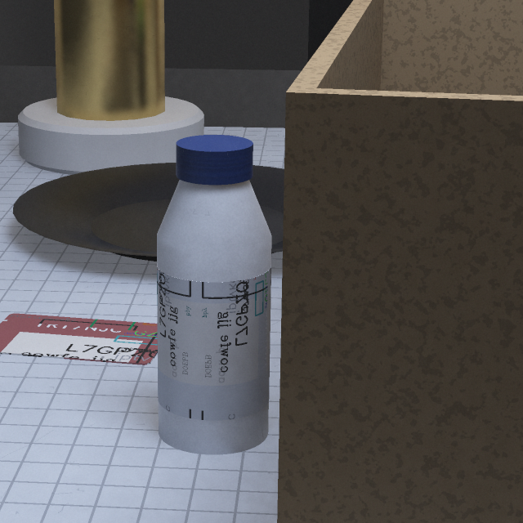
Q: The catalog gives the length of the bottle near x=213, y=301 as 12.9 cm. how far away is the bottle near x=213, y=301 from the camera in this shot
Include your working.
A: Actual size ~ 12.9 cm (given)
Opposite edges: (214, 135), (214, 454)
Size in pixels = 454 - 135 = 319 px
Focal length ~ 1400 px
Distance from the camera = focal length * actual size / size in pixels = 1400 * 12.9 / 319 = 56.6 cm
